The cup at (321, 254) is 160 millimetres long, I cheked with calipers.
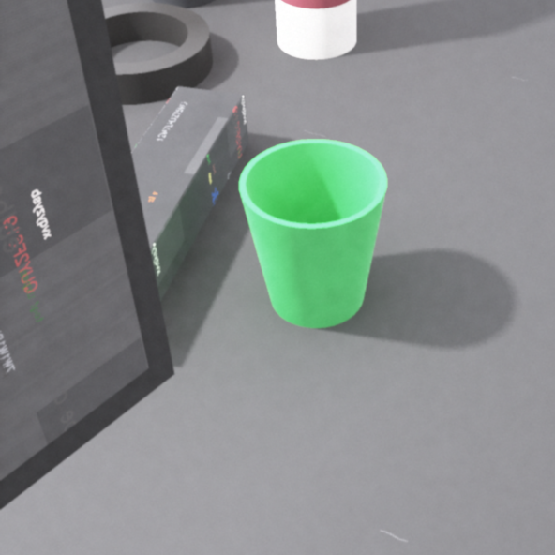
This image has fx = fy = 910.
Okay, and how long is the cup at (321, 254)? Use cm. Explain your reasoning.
Real size = 16.0 cm (your figure)
There's nothing to calculate: the length is 16.0 cm.
